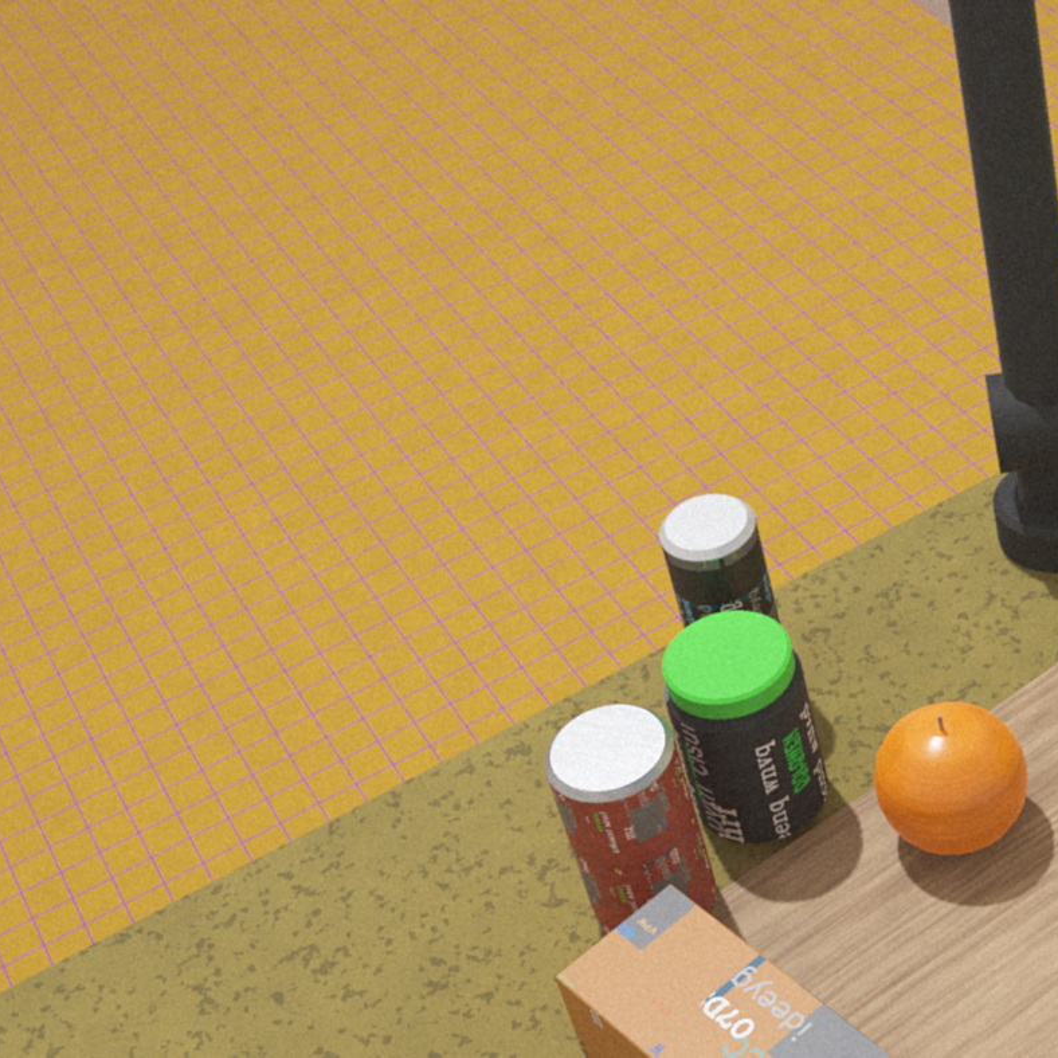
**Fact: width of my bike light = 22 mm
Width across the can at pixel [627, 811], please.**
65 mm

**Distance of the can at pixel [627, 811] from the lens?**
1166 mm

